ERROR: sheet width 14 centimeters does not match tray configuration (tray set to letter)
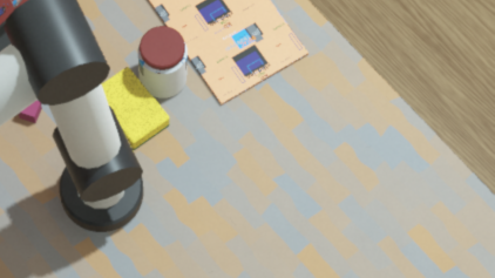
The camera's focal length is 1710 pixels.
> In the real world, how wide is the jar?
7 centimeters
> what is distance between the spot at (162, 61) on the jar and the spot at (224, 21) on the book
19 centimeters
